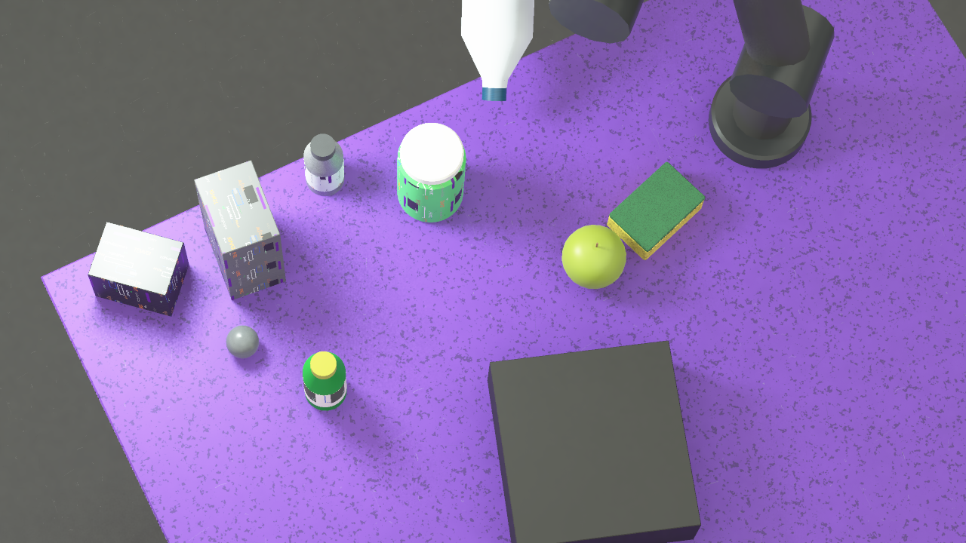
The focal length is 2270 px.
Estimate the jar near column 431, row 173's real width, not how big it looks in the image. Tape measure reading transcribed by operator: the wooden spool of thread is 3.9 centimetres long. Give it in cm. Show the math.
Depth ≈ 269.6 cm
Opposite edges: (398, 171), (464, 173)
Apparent size = √((464 − 398)² + (173 − 171)²) = 66 px
True size = depth × apparent size / focal length = 269.6 × 66 / 2270 = 7.8 cm
